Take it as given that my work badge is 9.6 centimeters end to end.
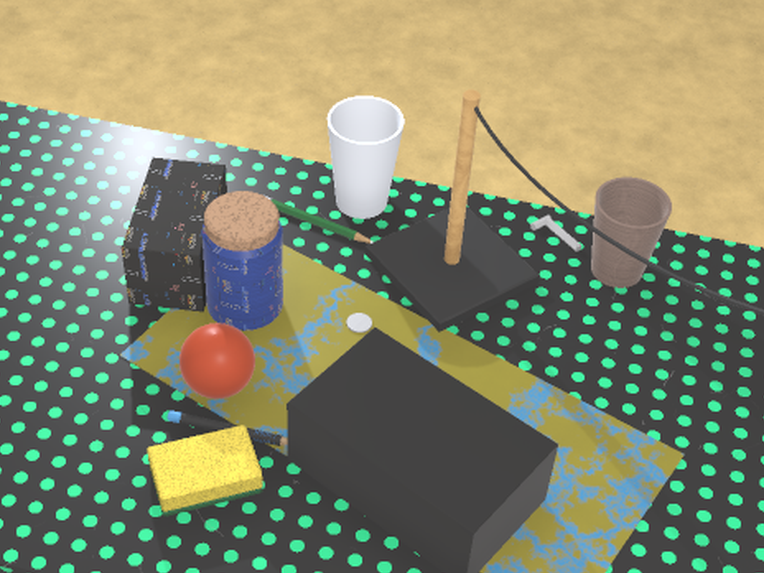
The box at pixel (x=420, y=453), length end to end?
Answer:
20.2 centimeters end to end.
